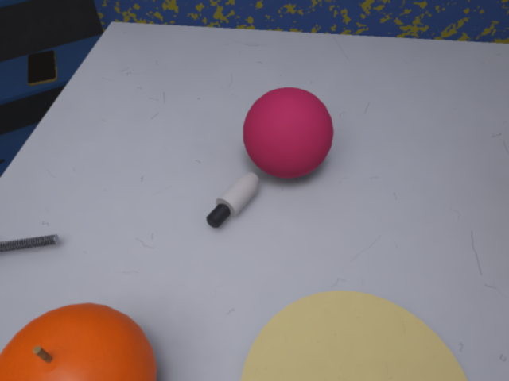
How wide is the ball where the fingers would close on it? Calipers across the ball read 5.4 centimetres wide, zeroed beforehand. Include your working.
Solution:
Actual span = 5.4 cm (given)
Answer: 5.4 cm
